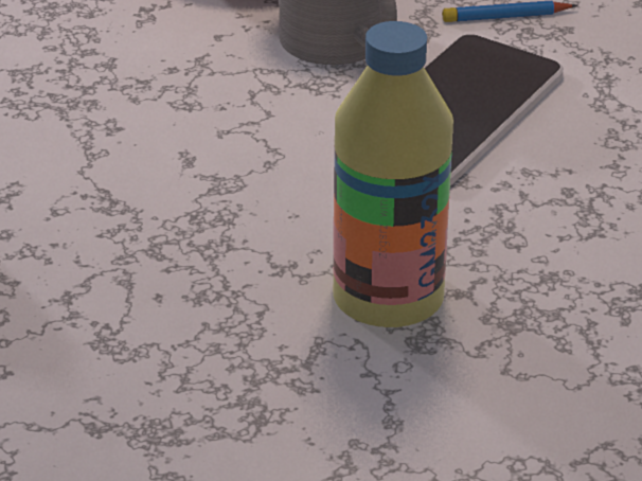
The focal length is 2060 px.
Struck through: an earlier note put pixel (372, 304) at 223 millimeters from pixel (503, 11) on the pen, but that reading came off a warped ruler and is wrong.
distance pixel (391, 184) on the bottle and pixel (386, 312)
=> I'd say 81 millimeters.
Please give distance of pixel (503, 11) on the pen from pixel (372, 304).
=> About 325 millimeters.
